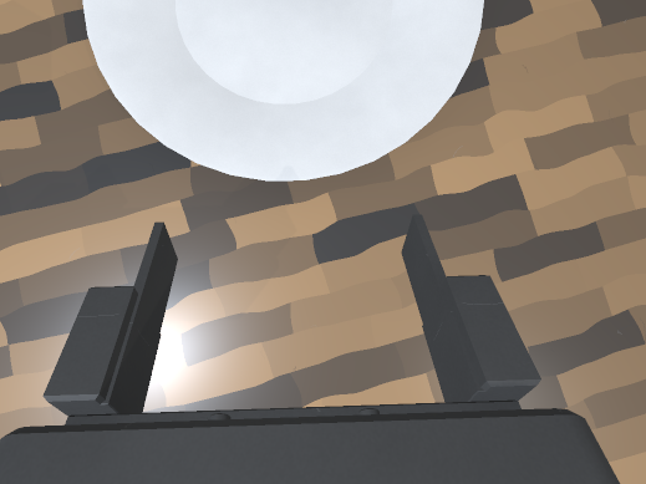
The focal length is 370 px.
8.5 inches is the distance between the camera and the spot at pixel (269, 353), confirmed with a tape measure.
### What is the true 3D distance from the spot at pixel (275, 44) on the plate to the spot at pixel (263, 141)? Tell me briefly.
I get 2.6 inches.

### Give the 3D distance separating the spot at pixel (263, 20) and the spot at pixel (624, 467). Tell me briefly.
It comes to 13.3 inches.

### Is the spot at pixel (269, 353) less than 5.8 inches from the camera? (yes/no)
No.

